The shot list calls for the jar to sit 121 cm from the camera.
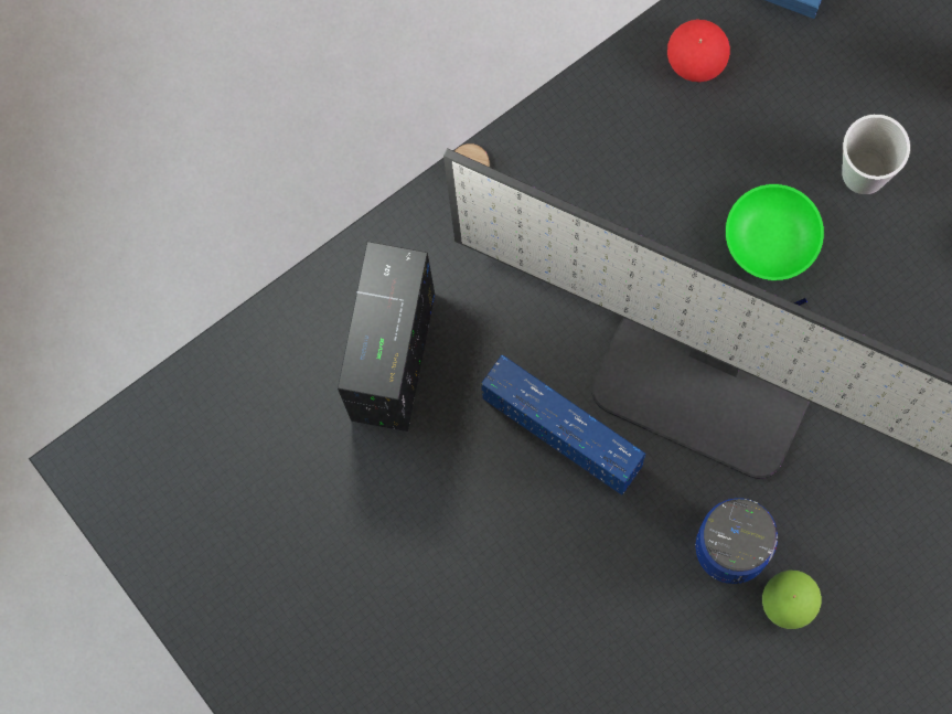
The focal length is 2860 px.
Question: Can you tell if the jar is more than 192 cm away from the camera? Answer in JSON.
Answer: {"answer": true}

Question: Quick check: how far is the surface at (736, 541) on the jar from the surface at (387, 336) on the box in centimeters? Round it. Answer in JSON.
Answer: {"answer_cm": 42}

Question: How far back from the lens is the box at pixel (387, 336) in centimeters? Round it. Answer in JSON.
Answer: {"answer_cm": 286}

